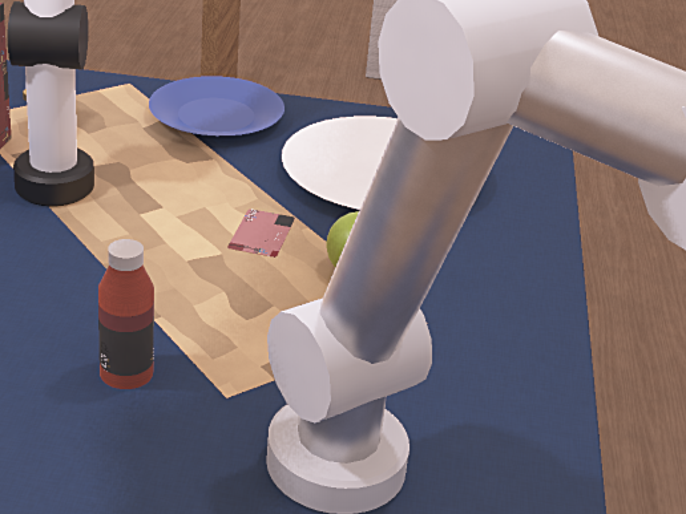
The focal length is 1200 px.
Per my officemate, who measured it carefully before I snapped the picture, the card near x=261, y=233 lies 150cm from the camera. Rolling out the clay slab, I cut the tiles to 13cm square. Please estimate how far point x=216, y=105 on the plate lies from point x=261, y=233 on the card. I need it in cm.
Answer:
35.7cm
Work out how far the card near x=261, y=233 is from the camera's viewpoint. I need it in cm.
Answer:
150cm
